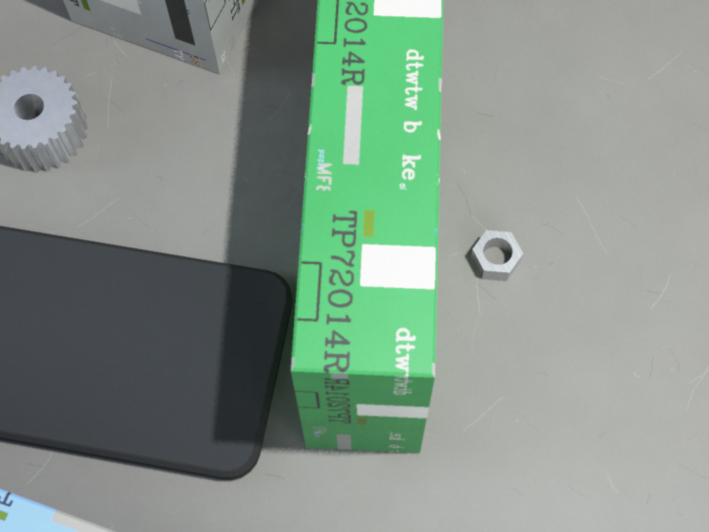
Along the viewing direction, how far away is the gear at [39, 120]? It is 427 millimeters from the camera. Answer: 427 millimeters
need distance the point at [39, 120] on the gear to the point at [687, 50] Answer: about 256 millimeters
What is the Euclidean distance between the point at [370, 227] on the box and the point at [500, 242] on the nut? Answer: about 106 millimeters
